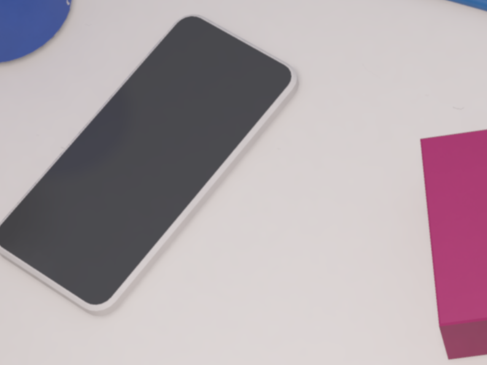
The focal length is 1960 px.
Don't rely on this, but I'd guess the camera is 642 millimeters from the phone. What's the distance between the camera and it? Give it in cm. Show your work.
Physical size ~ 14.2 cm
Edges: (43, 283), (245, 40)
Size in pixels = sqrt((245 - 43)**2 + (283 - 40)**2) = 316 px
Depth = focal length * physical size / size in pixels = 1960 * 14.2 / 316 = 88.1 cm
